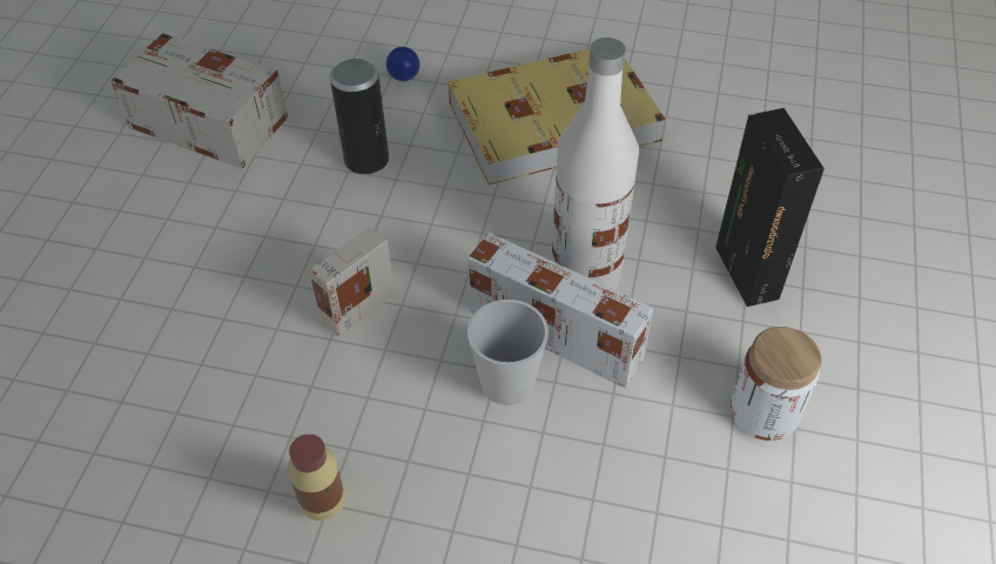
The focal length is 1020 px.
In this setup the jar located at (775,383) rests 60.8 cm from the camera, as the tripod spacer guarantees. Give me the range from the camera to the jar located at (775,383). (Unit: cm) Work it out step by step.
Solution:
Depth = 60.8 cm, as given
No estimate is needed, so the answer is 60.8 cm.
